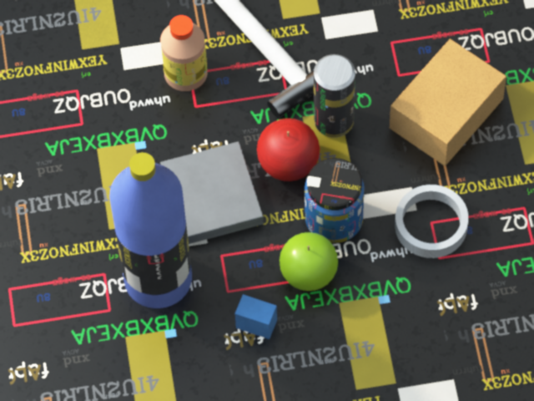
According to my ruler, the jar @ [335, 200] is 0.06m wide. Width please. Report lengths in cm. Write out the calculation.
Real size ≈ 6.0 cm (from the question)
No estimate is needed, so the answer is 6.0 cm.
